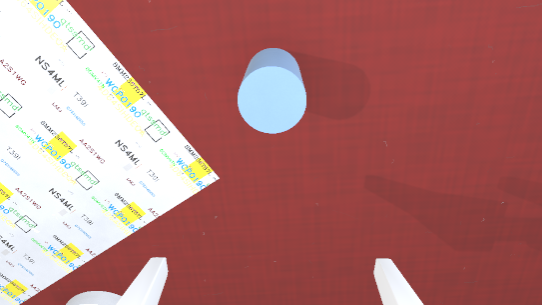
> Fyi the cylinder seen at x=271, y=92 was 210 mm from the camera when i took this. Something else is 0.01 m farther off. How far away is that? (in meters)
0.22 m
